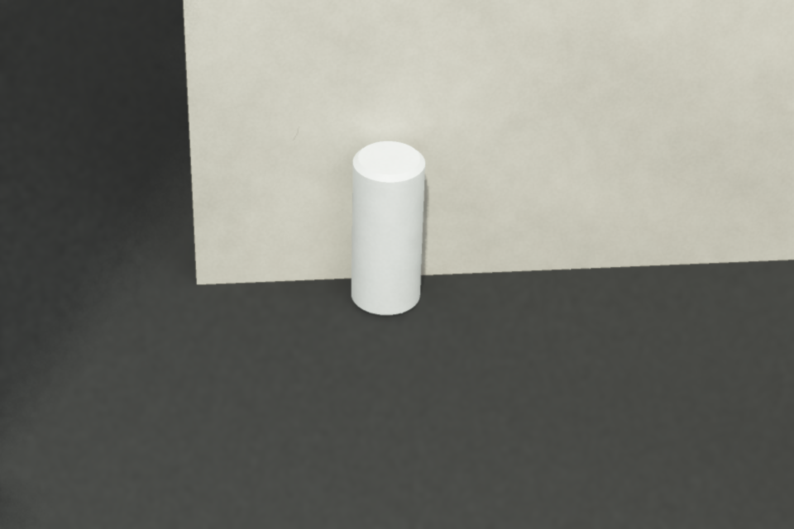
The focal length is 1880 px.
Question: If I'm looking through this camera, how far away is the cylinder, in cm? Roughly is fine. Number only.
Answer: 47

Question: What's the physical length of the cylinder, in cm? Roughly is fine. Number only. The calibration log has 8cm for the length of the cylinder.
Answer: 8

